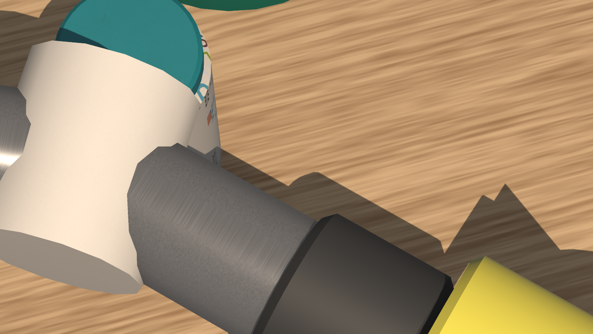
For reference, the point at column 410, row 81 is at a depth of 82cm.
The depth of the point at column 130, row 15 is 68.7cm.
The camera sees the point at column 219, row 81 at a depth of 82cm.
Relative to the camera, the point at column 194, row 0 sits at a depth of 82.2cm.
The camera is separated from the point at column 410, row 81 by 82cm.
